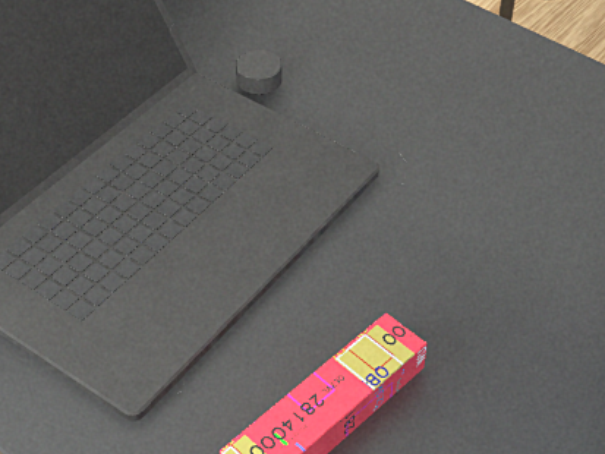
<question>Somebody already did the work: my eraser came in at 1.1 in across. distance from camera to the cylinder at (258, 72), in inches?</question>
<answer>43.7 in</answer>
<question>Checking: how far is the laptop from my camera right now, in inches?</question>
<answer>40.7 in</answer>
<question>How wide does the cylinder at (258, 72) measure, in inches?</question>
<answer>1.8 in</answer>
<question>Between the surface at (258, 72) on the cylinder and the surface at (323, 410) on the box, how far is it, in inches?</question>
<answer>16.7 in</answer>
